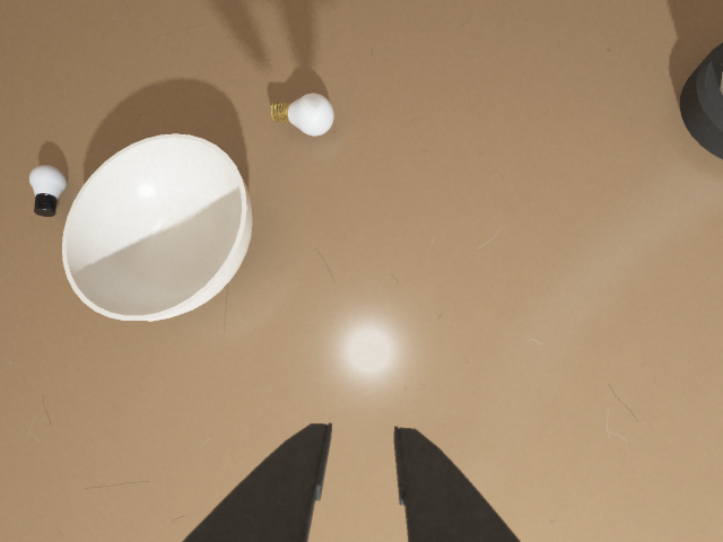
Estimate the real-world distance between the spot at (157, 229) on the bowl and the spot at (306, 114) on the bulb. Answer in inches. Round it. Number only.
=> 5
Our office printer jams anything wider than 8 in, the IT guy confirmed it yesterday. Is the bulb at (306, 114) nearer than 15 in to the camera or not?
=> yes
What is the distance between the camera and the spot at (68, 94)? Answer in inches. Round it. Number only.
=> 14
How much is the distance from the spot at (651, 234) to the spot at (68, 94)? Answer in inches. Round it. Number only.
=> 19
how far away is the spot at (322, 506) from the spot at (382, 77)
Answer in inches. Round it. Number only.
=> 12
